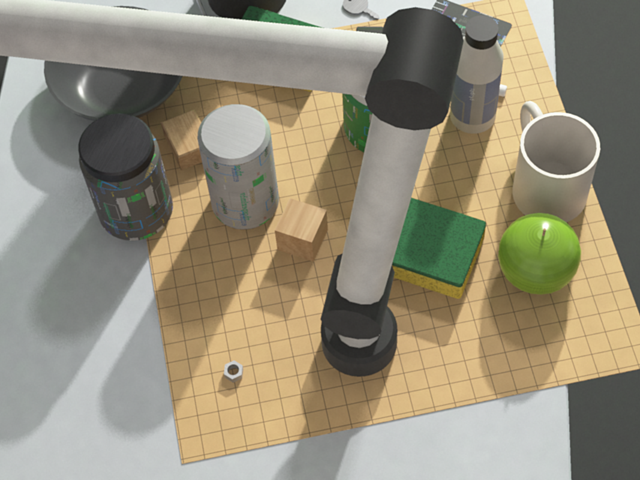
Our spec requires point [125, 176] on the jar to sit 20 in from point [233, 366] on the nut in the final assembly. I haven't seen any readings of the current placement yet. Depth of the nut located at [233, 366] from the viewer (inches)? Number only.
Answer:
46.9
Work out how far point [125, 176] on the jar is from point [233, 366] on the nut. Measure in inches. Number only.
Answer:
7.7
